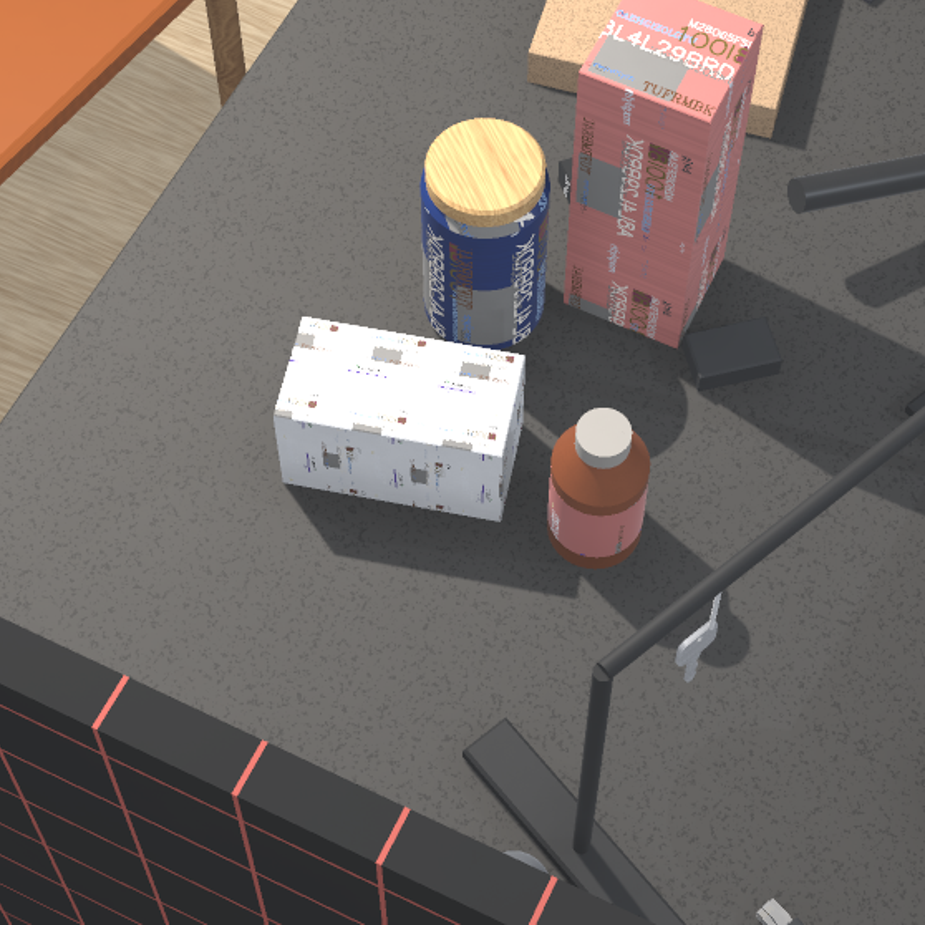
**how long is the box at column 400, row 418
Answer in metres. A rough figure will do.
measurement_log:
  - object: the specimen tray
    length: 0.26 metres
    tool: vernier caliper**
0.13 metres

